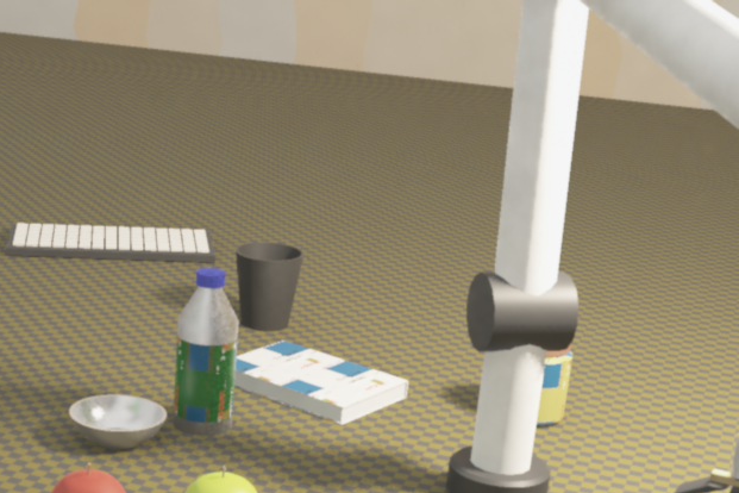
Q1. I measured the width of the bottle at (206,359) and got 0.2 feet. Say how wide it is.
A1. 0.2 feet

